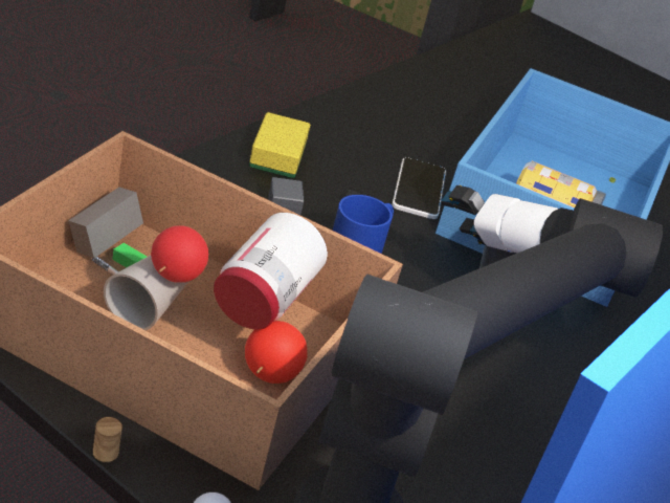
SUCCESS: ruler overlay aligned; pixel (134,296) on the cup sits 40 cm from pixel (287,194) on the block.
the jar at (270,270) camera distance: 159.4 cm
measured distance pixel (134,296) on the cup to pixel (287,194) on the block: 40 cm
